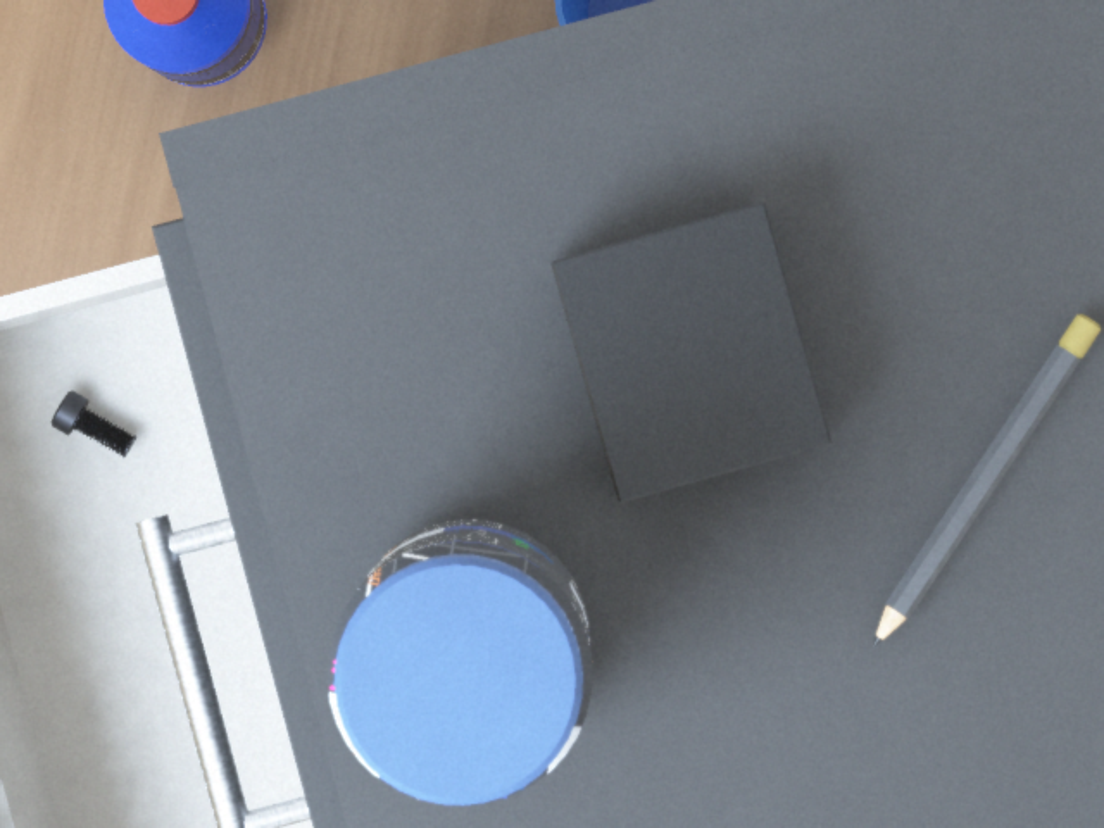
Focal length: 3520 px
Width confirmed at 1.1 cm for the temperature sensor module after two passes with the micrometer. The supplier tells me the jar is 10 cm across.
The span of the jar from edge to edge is 10 cm.
